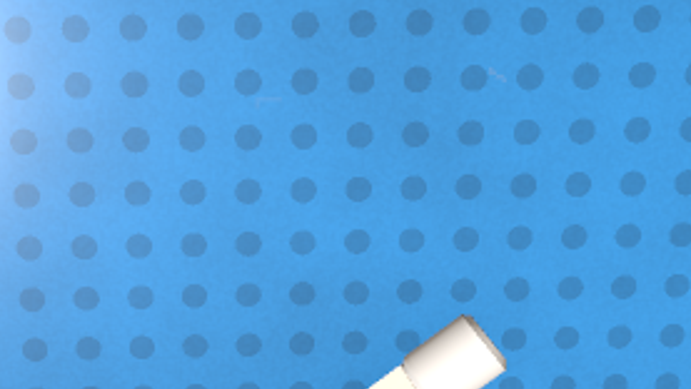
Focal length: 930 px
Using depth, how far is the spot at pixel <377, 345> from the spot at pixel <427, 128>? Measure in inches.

Roughly 1.4 in.

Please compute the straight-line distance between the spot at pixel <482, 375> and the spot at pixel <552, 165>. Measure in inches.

Roughly 1.3 in.

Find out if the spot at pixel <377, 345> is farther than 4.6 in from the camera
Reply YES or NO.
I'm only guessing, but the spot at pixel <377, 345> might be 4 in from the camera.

YES

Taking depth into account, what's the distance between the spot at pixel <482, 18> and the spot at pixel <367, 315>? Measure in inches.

Straight line: 2 in.

